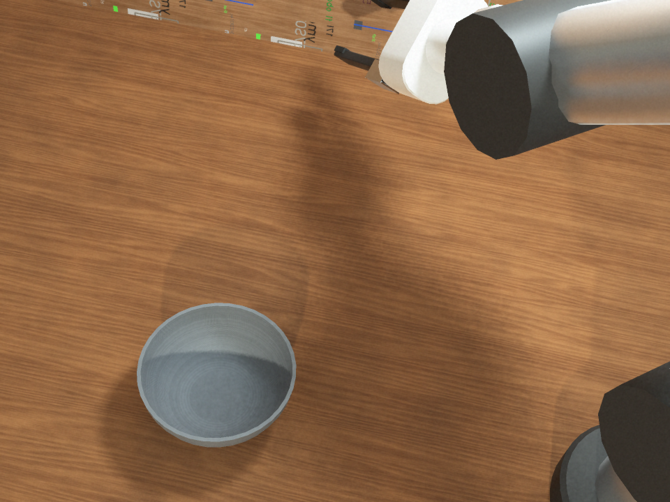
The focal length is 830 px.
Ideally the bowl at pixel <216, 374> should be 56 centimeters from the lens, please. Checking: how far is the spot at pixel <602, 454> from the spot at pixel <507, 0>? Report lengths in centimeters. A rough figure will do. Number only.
49
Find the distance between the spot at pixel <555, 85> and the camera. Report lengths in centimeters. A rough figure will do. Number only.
51
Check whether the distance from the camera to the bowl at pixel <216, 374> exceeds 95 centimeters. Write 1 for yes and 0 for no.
0
